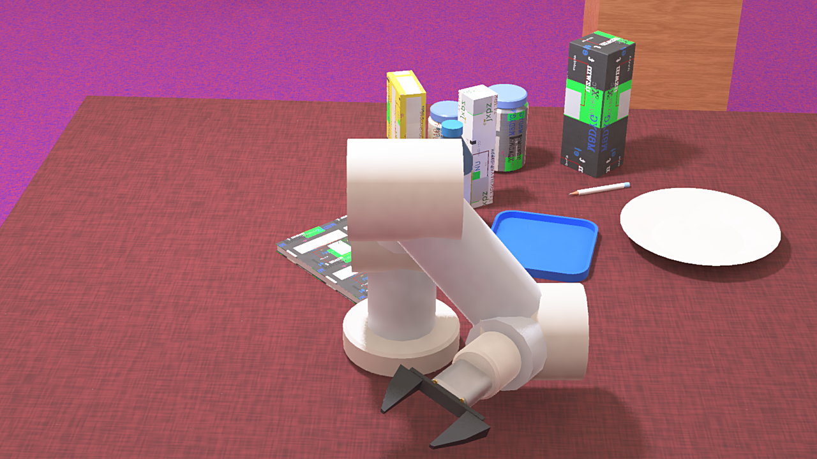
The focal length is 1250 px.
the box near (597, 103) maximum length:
0.22m
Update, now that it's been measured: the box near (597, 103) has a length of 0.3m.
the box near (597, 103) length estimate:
0.3m
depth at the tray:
2.41m
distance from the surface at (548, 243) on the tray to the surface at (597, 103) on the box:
0.36m
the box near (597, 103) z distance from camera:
2.59m
